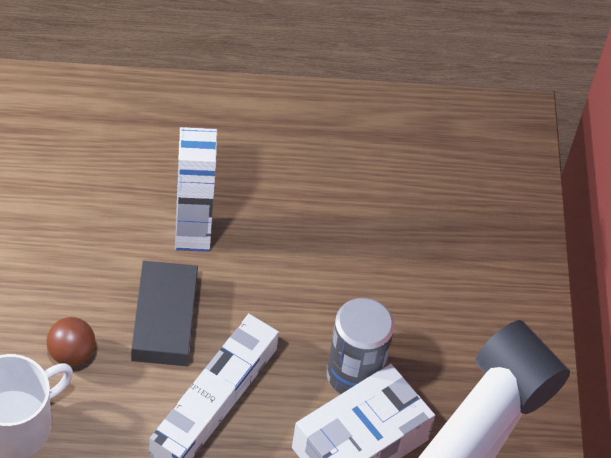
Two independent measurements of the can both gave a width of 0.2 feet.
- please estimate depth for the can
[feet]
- 6.4 feet.
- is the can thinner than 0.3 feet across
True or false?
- true
